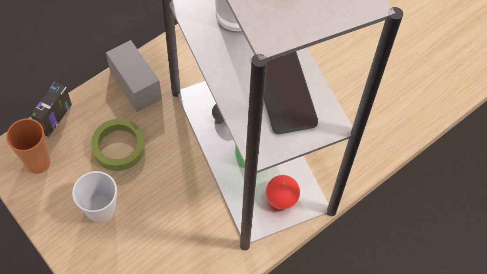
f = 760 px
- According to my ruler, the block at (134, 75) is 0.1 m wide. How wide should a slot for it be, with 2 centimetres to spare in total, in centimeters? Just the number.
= 12
